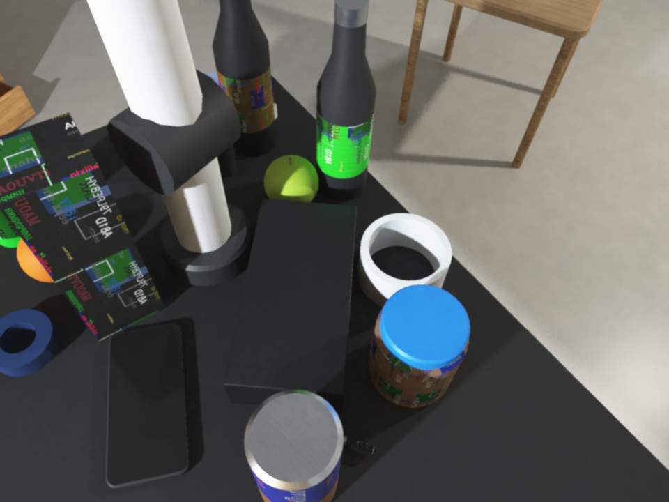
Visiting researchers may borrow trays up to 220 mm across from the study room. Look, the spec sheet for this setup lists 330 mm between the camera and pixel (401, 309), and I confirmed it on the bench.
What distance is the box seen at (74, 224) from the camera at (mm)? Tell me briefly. 302 mm.
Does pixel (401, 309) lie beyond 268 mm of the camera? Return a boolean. true
